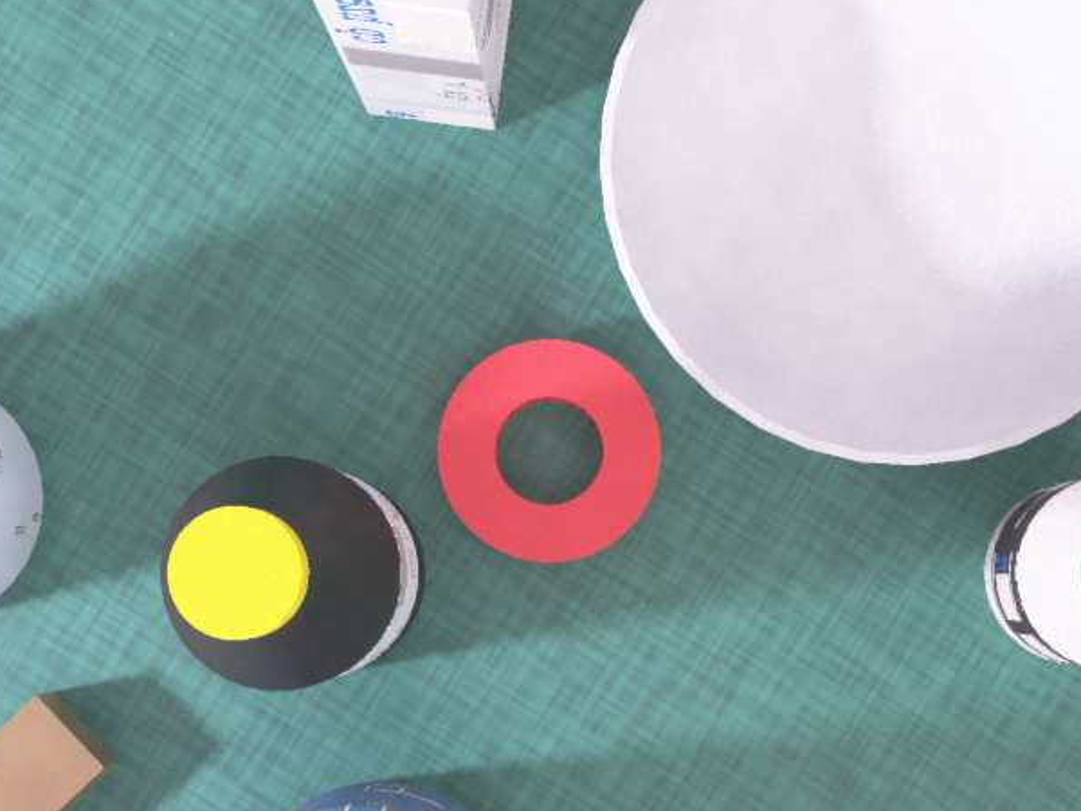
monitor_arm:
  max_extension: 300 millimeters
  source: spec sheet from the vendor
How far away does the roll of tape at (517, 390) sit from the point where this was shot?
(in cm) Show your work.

Actual span ≈ 6.5 cm
Edge pixels: (438, 450), (660, 450)
Span in pixels = 660 - 438 = 222 px
Focal length ≈ 3030 px
Distance from the camera = focal length × actual span / span in pixels = 3030 × 6.5 / 222 = 88.7 cm
